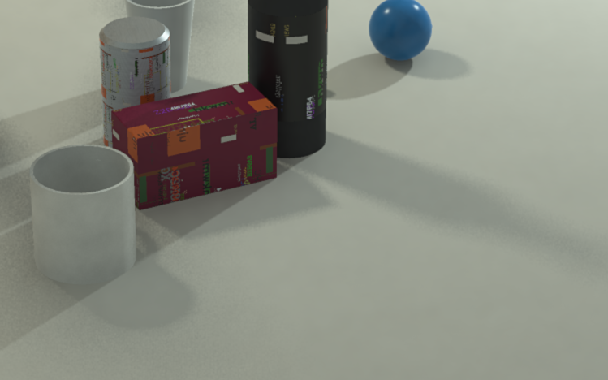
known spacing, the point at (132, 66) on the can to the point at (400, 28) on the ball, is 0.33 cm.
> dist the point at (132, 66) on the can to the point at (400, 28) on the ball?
I think there's been a mix-up: it looks like 0.33m, not 0.33 cm.
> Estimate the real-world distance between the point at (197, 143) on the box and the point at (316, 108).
approx. 0.14m
